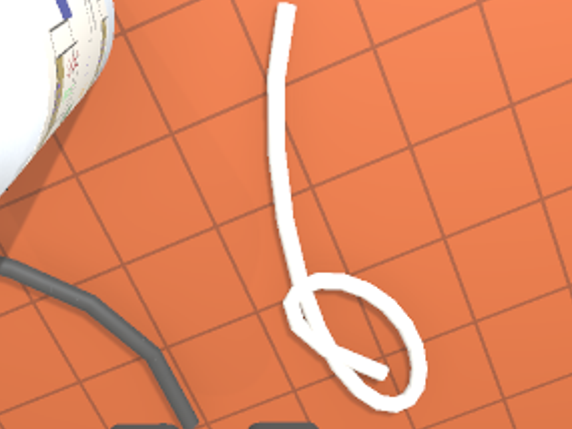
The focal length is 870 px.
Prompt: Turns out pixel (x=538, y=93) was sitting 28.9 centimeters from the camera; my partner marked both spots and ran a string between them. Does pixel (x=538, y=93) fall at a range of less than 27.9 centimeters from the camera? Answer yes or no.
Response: No

